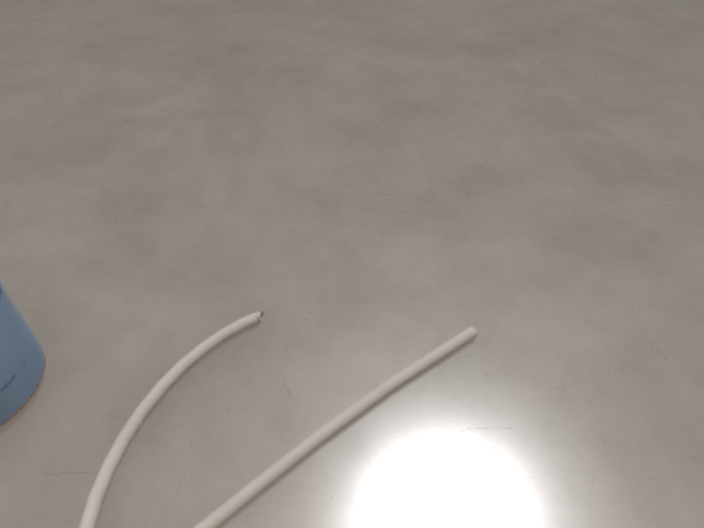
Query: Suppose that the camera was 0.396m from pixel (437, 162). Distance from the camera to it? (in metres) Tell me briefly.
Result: 0.396m, going by the figure you gave.
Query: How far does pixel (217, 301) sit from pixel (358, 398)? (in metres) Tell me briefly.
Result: Straight line: 0.099m.
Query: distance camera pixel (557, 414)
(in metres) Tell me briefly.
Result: 0.239m.
